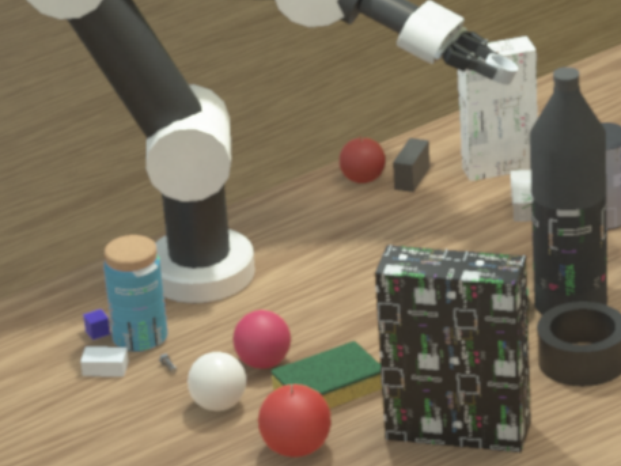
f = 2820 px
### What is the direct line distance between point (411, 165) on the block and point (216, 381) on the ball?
About 0.54 meters

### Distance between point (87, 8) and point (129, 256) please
About 0.29 meters

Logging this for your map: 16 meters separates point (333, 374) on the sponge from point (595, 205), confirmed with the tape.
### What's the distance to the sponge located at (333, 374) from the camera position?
About 3.22 meters

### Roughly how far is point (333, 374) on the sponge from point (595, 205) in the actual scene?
About 0.36 meters, going by the photo. Is 16 meters a typo?

